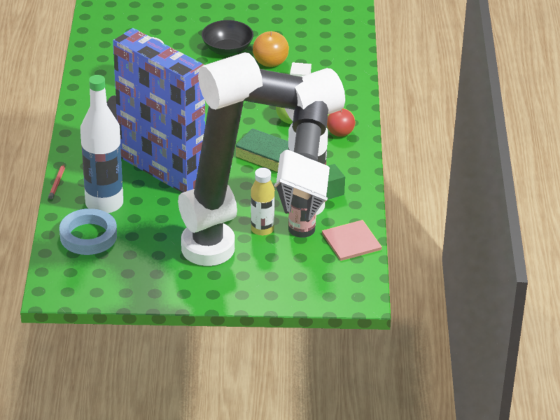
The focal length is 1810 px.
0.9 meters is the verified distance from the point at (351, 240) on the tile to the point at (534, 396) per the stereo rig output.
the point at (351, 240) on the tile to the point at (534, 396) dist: 0.9 meters.
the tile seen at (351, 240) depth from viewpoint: 2.9 meters.
